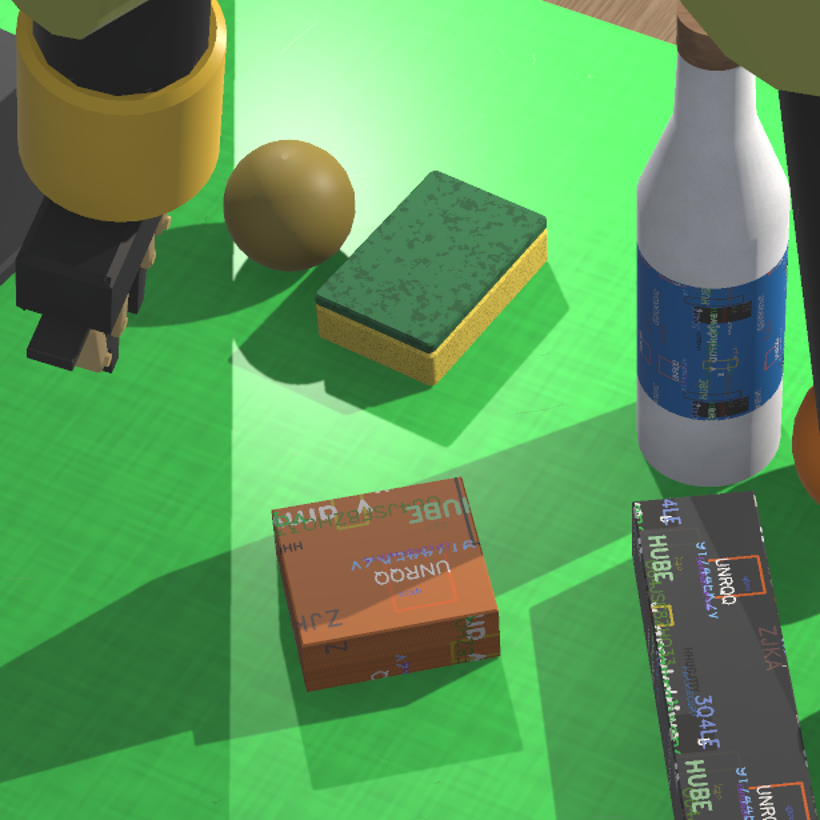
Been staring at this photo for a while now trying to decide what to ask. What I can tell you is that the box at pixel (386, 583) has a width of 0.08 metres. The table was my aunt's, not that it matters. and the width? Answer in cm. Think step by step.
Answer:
True size = 8.0 cm, as given
So the width is 8.0 cm.
